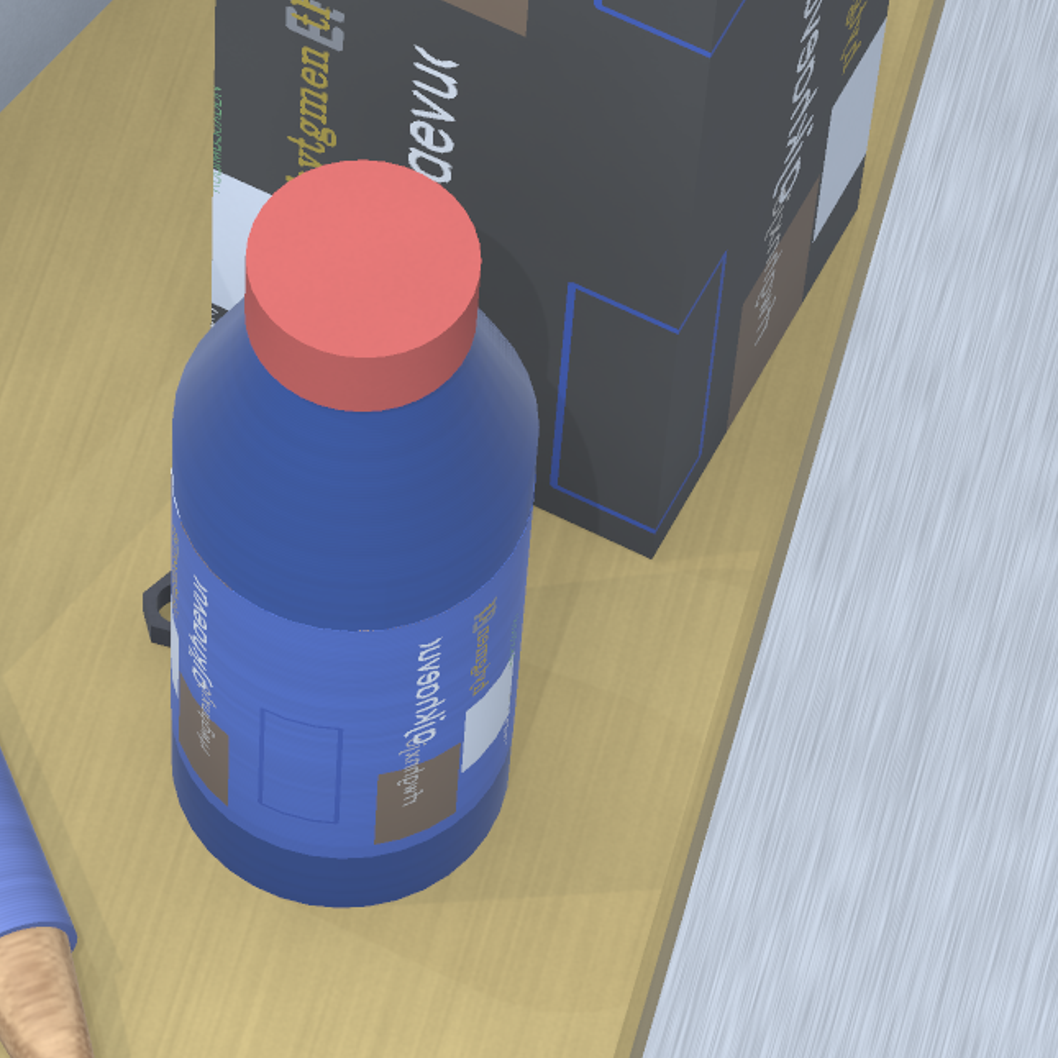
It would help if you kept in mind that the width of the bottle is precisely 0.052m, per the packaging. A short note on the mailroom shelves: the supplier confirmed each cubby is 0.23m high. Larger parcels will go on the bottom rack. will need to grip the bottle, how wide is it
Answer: You said it's 0.052m.
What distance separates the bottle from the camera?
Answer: 1.022m.
